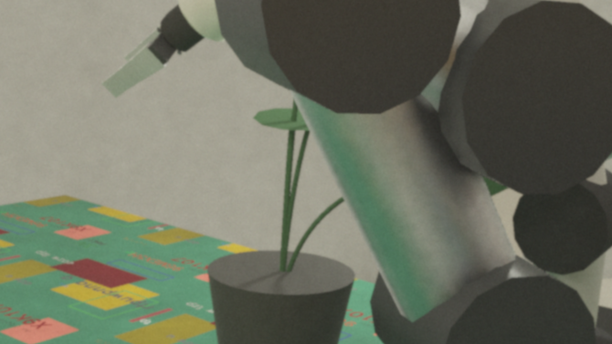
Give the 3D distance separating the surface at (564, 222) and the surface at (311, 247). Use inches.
~115 inches.

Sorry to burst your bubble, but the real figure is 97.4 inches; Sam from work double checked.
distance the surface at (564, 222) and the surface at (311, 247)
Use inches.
97.4 inches.

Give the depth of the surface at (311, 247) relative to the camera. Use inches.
~121.6 inches.

